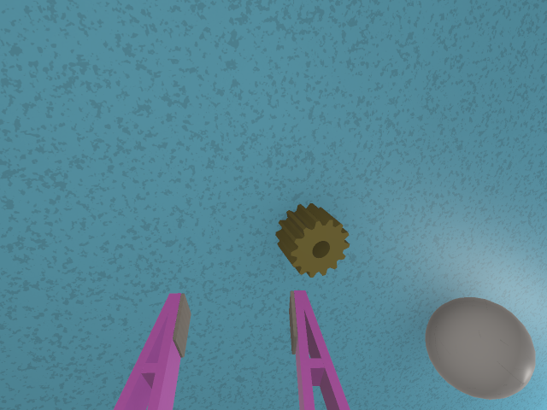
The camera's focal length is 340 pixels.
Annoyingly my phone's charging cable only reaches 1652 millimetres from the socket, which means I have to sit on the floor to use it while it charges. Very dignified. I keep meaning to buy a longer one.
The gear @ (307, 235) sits 161 millimetres from the camera.
